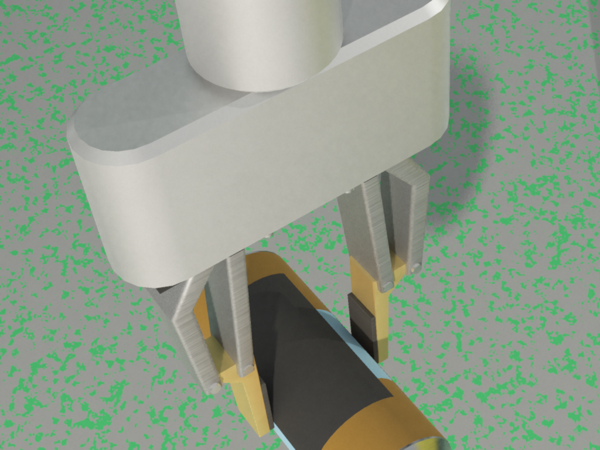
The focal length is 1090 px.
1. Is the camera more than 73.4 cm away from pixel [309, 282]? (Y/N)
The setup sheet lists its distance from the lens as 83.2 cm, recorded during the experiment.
Y.
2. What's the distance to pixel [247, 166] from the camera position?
Approx. 44.1 cm.
